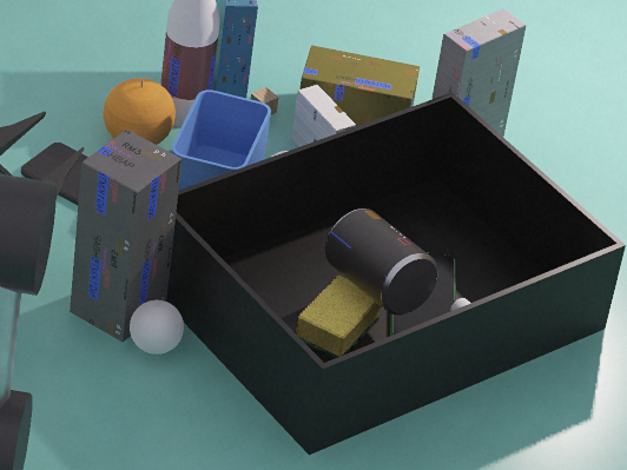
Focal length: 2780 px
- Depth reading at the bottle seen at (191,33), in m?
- ~3.13 meters
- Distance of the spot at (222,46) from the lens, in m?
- ~3.17 meters
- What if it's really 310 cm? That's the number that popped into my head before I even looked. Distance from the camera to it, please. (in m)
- ~3.17 meters
